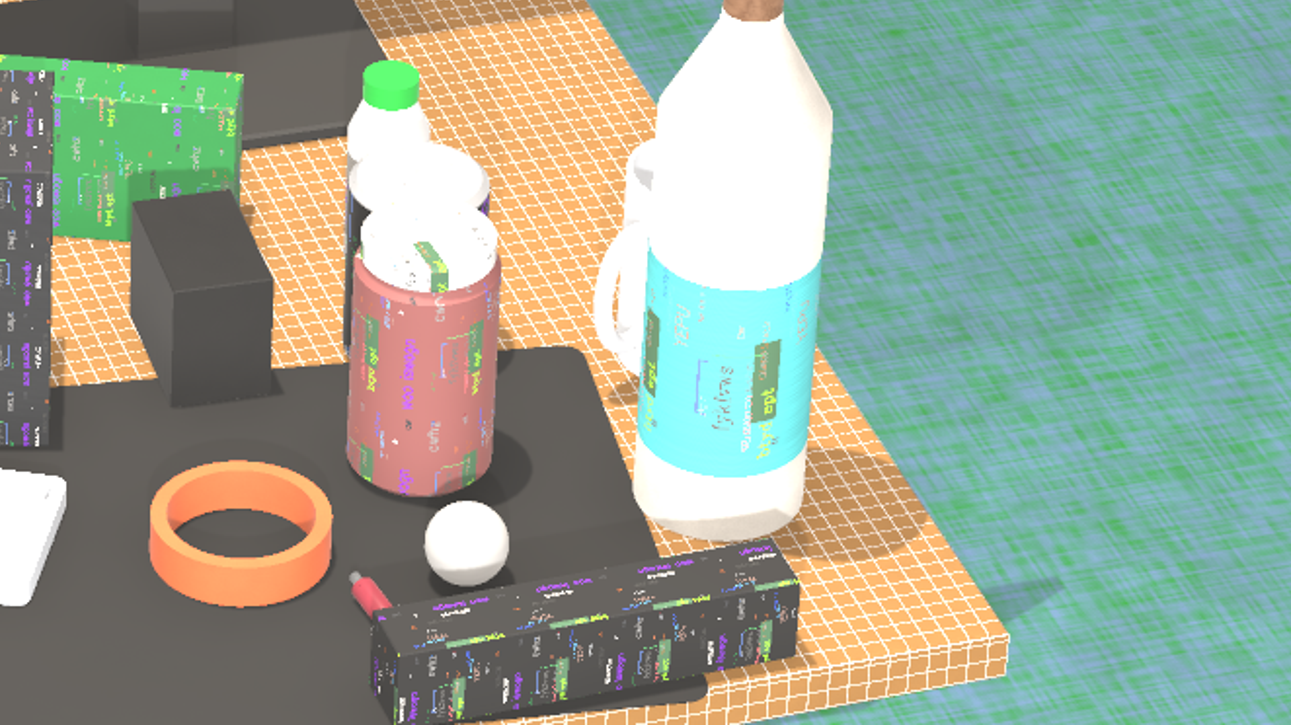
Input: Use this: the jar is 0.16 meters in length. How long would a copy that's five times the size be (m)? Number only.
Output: 0.8
